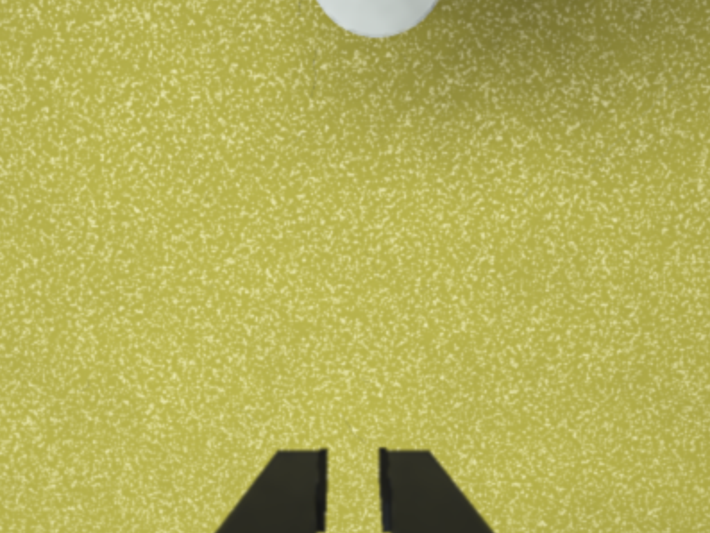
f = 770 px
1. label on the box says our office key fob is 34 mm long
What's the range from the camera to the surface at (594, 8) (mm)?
308 mm.
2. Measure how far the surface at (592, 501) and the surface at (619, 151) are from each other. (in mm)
172 mm.
